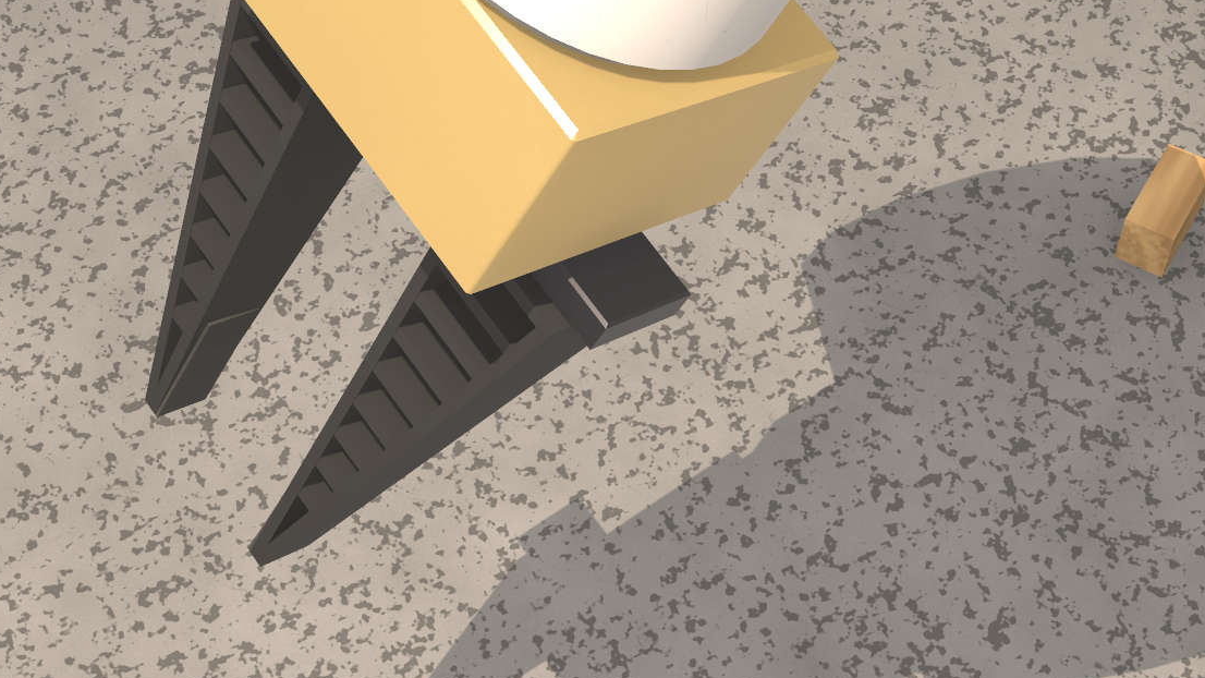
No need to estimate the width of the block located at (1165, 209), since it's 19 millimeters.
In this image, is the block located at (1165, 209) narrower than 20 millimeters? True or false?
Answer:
True.
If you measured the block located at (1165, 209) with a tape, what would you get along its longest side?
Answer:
42 millimeters.
